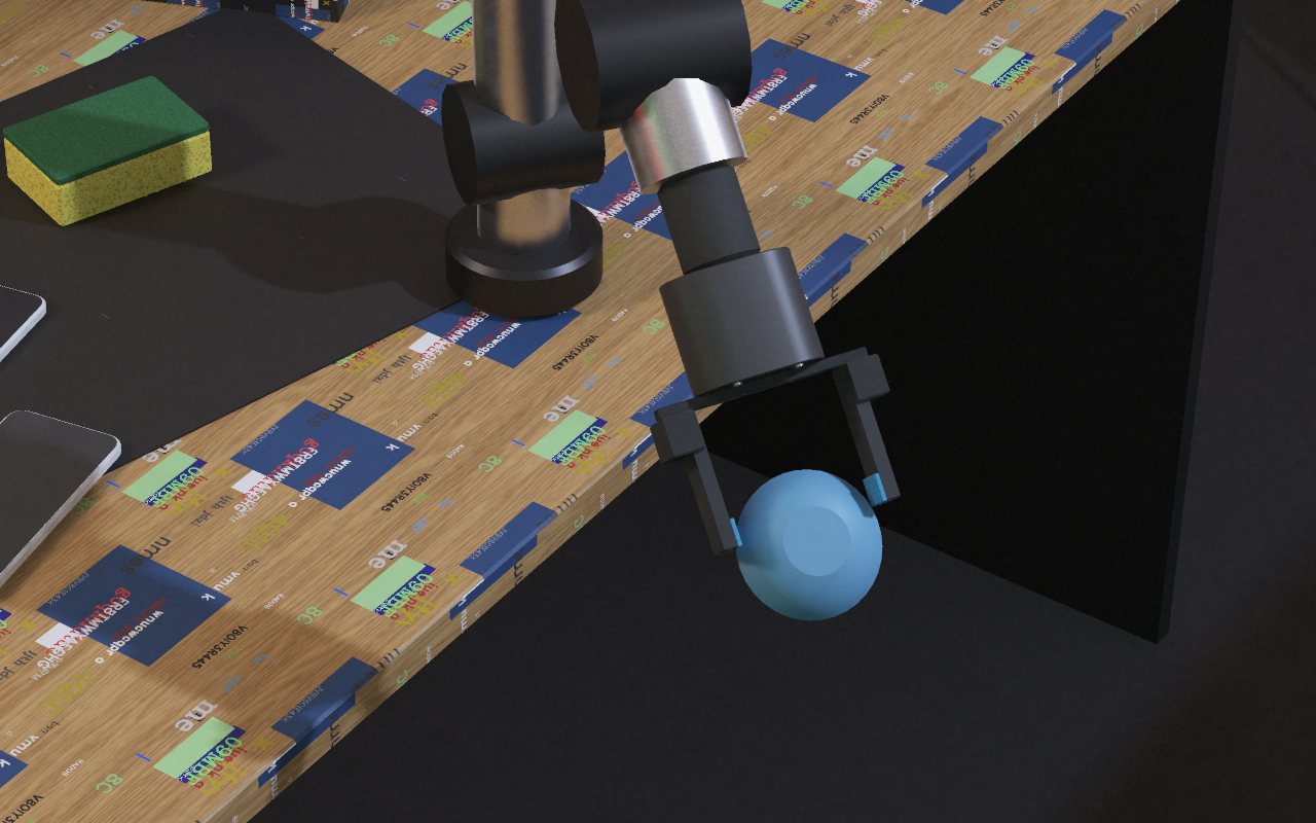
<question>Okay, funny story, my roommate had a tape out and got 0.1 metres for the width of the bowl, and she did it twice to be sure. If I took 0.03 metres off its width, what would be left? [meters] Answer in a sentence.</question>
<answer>It works out to 0.07 metres.</answer>
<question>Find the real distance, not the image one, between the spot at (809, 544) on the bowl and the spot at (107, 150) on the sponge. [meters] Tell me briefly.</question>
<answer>0.97 metres</answer>
